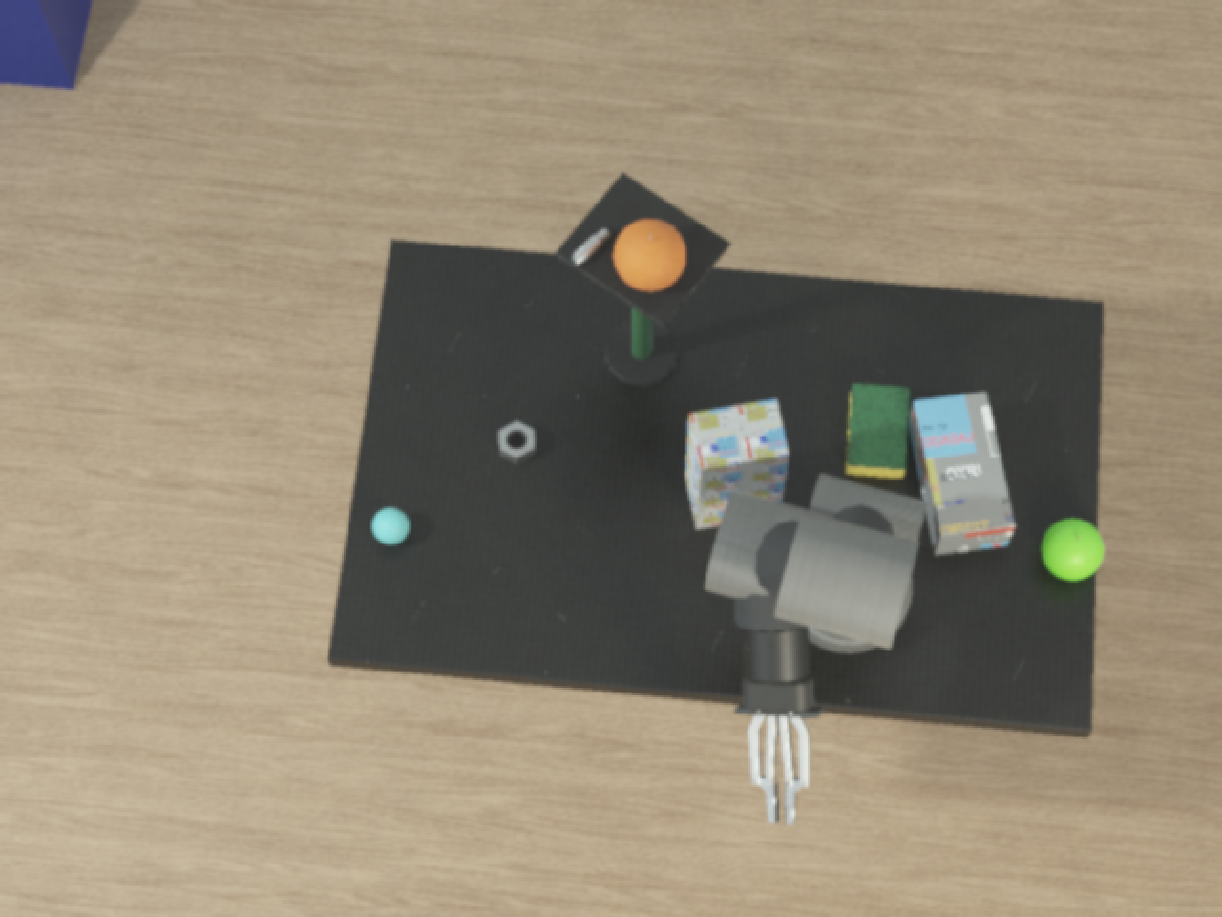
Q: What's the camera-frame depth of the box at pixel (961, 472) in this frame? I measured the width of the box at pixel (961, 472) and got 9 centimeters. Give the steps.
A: Actual size = 9.0 cm (as stated)
Edge pixels: (920, 481), (1000, 465)
Size in pixels = sqrt((1000 - 920)^2 + (481 - 465)^2) = 82 px
Focal length ≈ 2480 px
Depth = focal length * actual size / size in pixels = 2480 * 9.0 / 82 = 272.2 cm
